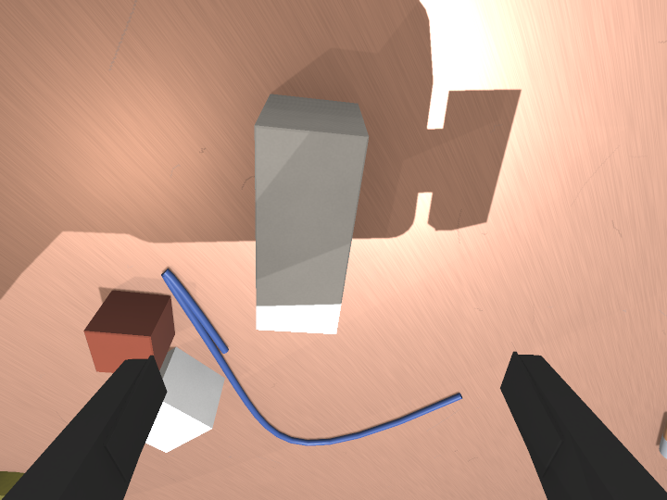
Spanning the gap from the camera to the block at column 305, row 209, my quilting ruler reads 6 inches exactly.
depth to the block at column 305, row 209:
6 inches
